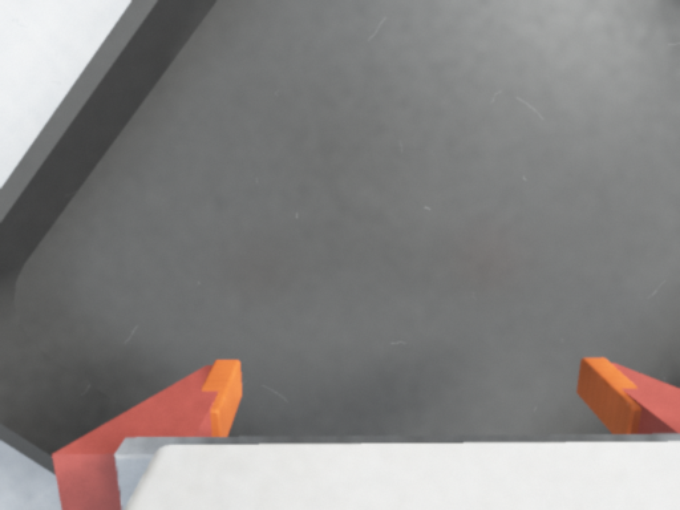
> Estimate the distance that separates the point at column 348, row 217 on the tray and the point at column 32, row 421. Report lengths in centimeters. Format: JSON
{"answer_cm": 11.6}
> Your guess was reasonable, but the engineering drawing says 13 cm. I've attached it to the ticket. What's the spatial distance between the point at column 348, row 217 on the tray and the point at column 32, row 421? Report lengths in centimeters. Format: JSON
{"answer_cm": 13}
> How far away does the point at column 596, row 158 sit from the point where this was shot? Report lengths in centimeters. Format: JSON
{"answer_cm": 18.8}
